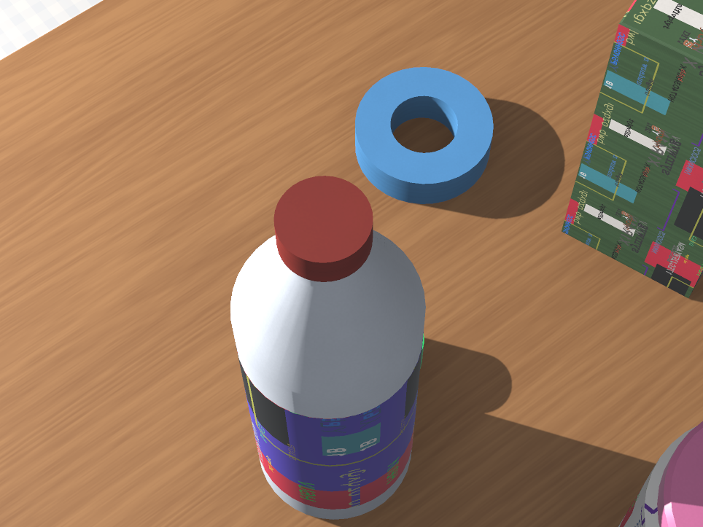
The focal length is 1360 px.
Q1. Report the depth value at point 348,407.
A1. ~461 millimeters

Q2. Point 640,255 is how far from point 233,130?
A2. ~205 millimeters

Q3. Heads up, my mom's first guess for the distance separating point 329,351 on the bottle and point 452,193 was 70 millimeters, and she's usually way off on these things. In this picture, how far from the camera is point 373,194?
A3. ~650 millimeters

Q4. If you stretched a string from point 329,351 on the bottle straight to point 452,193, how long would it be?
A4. ~221 millimeters

